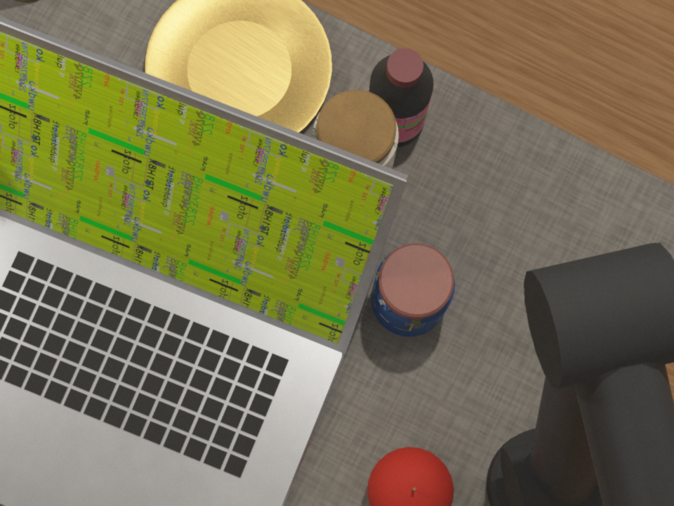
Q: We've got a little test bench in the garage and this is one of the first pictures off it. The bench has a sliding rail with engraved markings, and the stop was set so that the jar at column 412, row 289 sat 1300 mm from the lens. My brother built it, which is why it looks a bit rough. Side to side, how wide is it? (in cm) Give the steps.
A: Depth ≈ 130.0 cm (your figure)
Endpoints: (377, 272), (447, 307)
Size in the image = √((447 - 377)² + (307 - 272)²) = 78 px
Focal length ≈ 1250 px
Real size = depth × size in the image / focal length = 130.0 × 78 / 1250 = 8.1 cm
